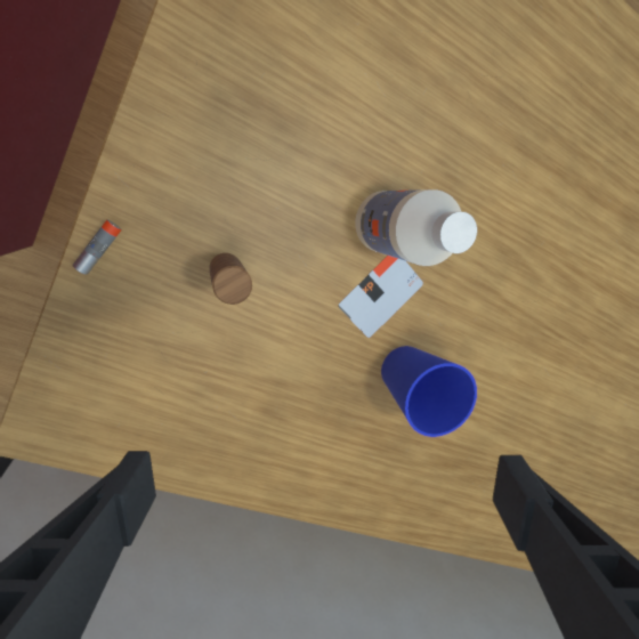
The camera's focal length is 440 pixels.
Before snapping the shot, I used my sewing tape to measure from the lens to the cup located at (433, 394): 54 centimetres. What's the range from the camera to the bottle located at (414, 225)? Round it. 38 centimetres
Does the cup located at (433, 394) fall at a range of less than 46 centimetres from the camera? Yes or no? No
